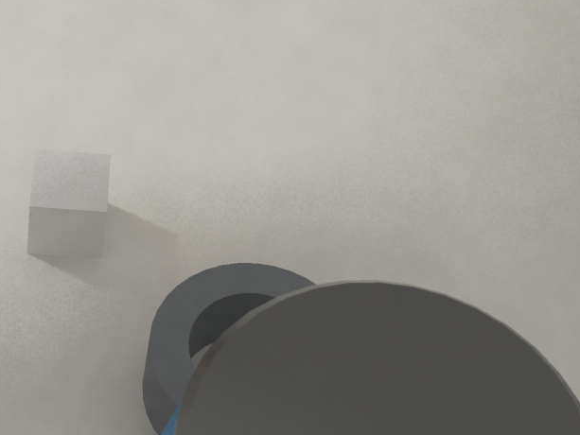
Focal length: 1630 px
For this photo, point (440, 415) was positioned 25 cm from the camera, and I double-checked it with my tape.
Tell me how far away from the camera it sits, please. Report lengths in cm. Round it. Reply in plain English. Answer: The camera sees point (440, 415) at a depth of 25 cm.
